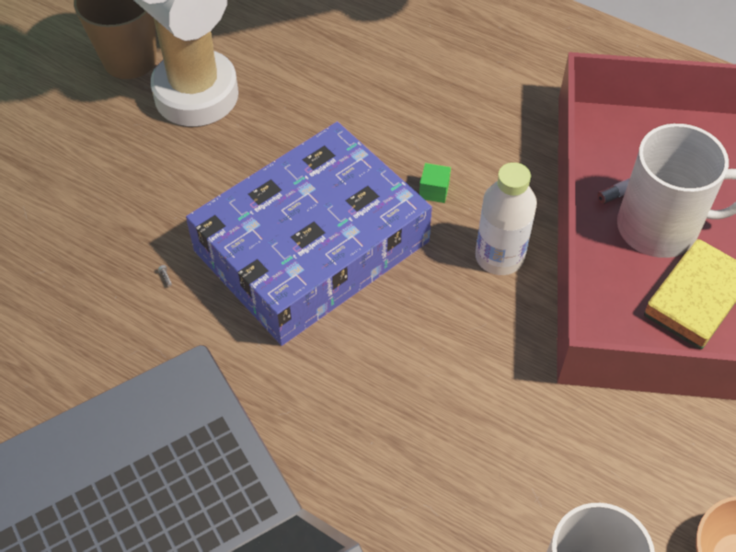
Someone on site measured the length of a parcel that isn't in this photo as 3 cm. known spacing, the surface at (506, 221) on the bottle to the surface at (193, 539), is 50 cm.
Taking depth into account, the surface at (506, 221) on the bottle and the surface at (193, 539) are 50 cm apart.
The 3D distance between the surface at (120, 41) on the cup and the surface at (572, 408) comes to 77 cm.
